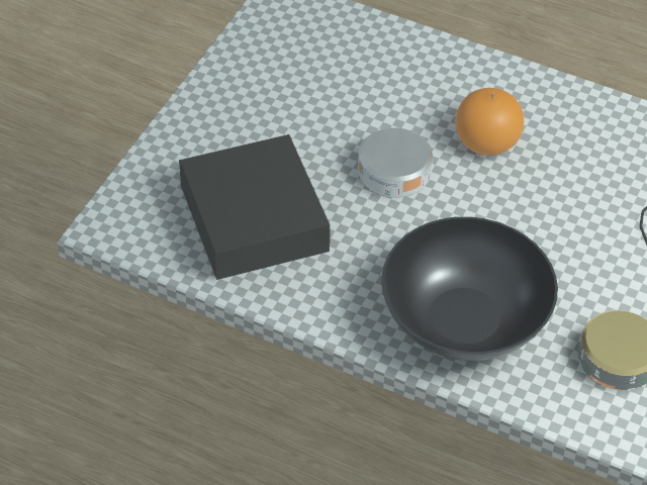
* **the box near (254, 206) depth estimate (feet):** 6
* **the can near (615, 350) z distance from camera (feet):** 5.7
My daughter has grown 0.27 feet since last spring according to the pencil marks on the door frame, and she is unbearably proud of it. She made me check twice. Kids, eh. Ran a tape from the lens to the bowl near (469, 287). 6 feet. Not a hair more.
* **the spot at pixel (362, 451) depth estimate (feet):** 8.4
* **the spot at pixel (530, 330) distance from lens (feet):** 5.8
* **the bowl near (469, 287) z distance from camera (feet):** 6
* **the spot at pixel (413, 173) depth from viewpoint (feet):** 6.2
